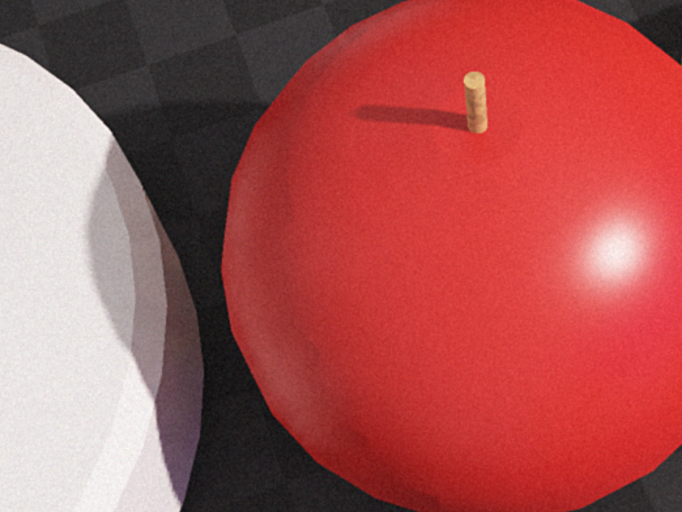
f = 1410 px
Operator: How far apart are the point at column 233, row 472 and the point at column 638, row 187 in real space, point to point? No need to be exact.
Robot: Around 4 inches
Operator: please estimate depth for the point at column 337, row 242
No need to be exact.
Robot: Around 7 inches
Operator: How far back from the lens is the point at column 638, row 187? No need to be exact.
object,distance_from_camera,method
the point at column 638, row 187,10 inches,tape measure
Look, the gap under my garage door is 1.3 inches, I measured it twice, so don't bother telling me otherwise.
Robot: 10 inches
